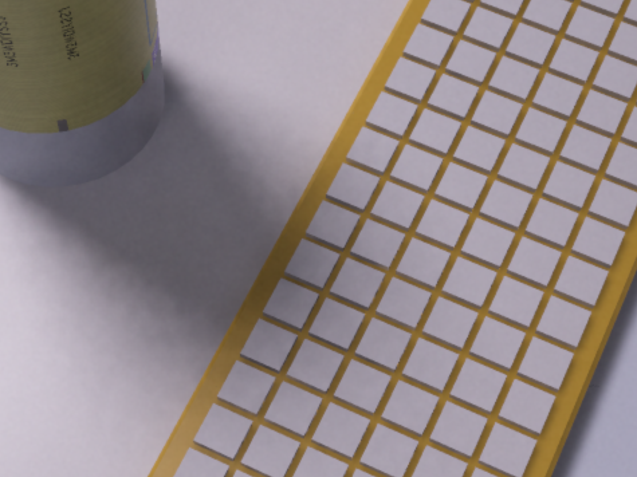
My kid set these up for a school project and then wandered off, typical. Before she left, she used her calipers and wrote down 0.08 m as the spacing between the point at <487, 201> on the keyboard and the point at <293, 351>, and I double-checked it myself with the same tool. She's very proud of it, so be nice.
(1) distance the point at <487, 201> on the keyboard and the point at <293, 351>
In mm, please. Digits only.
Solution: 80
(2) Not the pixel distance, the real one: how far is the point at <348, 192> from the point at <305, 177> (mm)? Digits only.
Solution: 23
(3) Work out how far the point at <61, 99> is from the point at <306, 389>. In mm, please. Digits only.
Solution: 113
